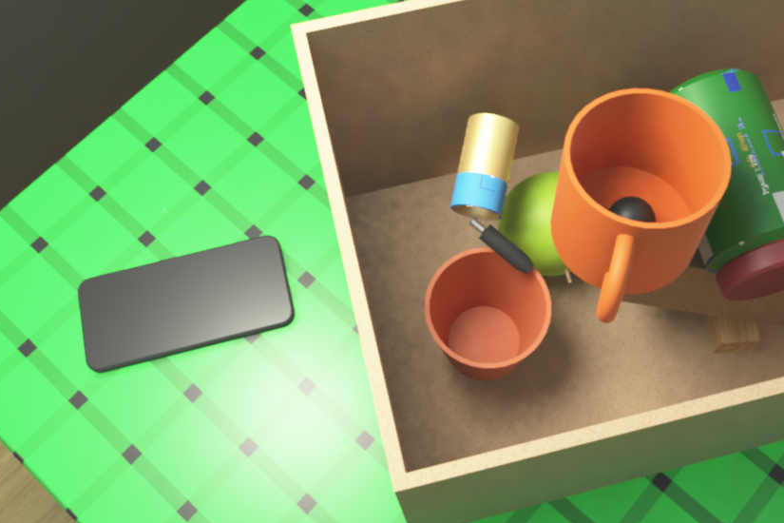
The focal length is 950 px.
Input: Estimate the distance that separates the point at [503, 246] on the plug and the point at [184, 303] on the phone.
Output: Roughly 24.3 cm.
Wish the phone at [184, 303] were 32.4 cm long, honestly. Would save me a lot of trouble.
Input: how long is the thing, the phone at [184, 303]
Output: Around 14.9 cm, longest side.
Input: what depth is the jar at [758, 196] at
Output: Close to 53.9 cm.
